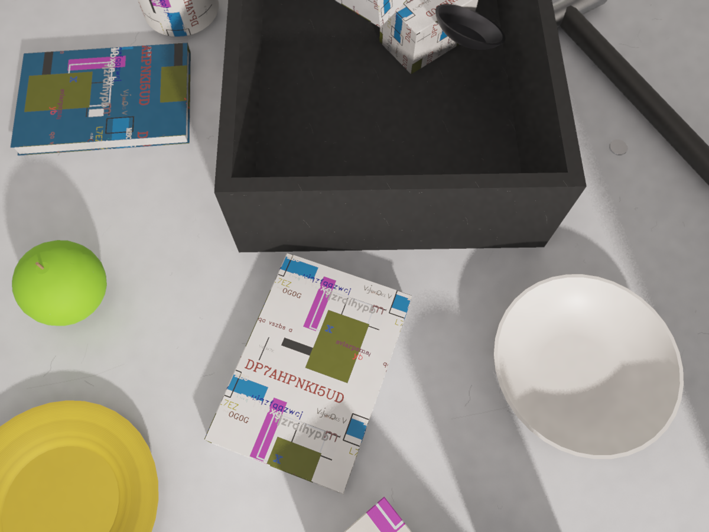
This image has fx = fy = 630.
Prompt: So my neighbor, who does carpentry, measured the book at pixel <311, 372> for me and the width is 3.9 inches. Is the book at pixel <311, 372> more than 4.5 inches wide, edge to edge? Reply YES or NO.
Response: NO

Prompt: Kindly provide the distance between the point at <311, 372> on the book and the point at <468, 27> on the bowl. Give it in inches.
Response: about 12.3 inches

